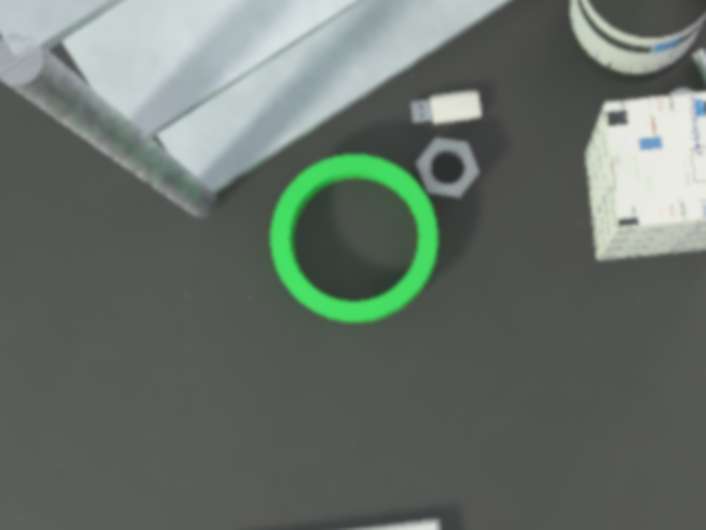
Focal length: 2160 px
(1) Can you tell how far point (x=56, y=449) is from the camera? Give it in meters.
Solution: 1.29 m
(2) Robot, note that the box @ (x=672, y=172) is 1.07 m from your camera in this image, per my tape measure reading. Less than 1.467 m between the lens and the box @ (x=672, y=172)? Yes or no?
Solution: yes
